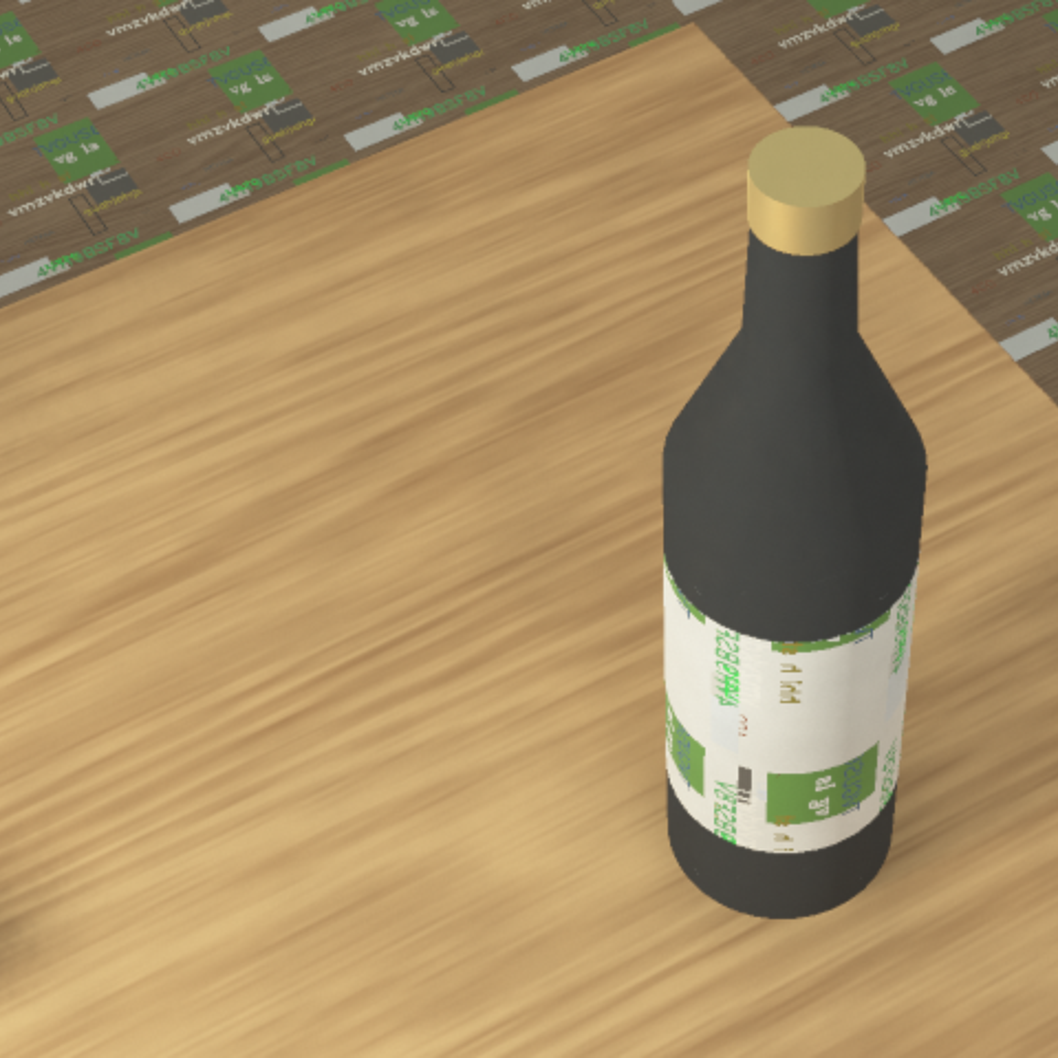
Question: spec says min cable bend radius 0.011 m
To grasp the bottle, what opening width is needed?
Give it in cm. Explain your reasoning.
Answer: Distance ~ 81.1 cm
Edge pixels: (665, 524), (923, 520)
Size in the image = sqrt((923 - 665)**2 + (524 - 520)**2) = 258 px
Focal length ~ 2840 px
Real size = distance * size in the image / focal length = 81.1 * 258 / 2840 = 7.4 cm
